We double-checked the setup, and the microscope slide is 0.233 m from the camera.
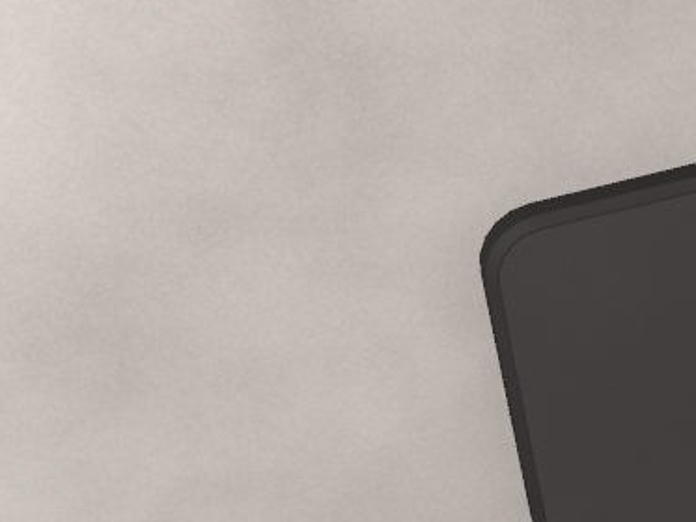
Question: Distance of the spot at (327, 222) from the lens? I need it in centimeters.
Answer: 21.7 centimetres

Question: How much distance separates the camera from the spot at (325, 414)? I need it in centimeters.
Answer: 23.2 centimetres

